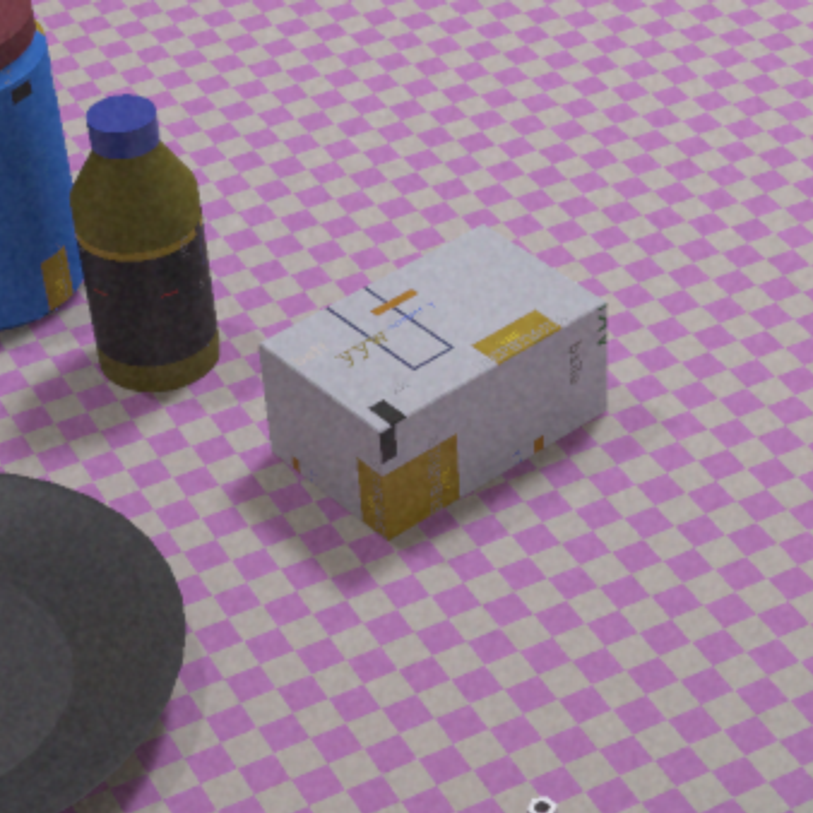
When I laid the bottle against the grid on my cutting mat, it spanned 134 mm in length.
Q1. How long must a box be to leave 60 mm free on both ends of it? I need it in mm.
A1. 254 mm

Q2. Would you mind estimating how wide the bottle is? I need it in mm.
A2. 54 mm

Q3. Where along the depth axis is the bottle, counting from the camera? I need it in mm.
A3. 1005 mm

